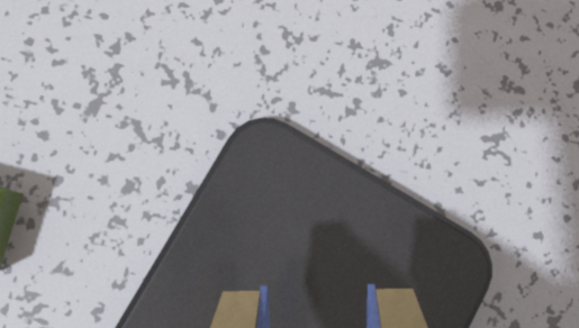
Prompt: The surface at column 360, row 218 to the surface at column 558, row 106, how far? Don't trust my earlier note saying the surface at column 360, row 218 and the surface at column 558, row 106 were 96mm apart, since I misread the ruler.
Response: They're about 67mm apart.

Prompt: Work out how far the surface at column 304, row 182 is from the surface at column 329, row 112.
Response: Just about 22mm.

